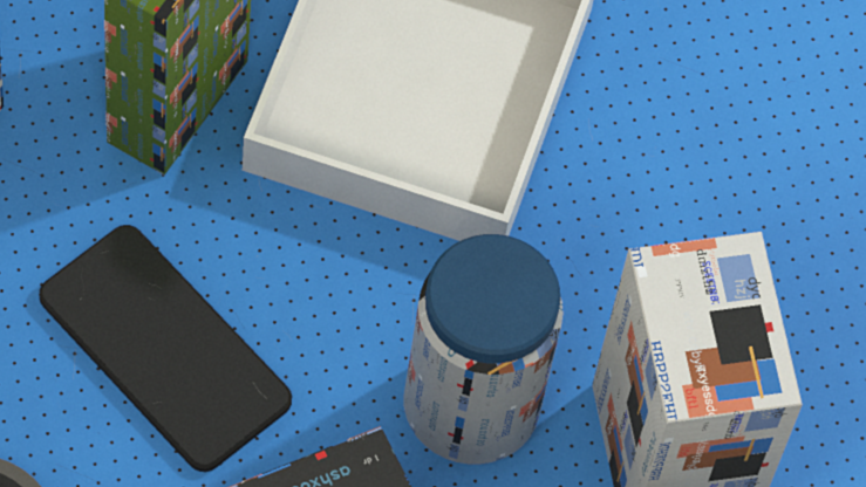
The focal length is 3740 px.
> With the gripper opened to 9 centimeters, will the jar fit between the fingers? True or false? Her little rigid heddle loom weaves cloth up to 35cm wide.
true
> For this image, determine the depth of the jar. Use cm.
approx. 191 centimeters
